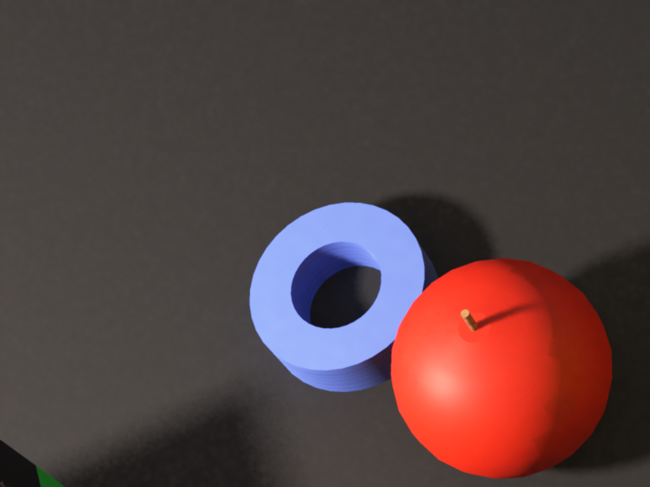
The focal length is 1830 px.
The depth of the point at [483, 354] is 534 mm.
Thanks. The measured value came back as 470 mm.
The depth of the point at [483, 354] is 470 mm.
